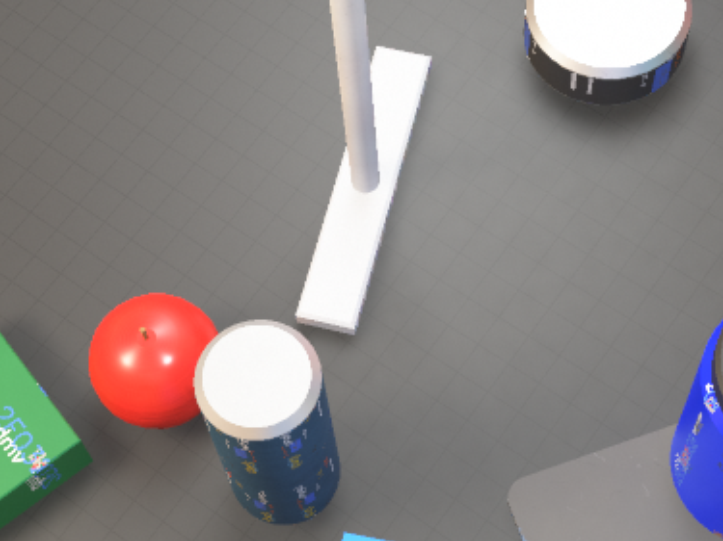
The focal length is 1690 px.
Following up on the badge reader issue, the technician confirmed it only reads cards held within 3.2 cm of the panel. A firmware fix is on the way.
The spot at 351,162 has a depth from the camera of 83.7 cm.
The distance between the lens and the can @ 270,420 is 68.5 cm.
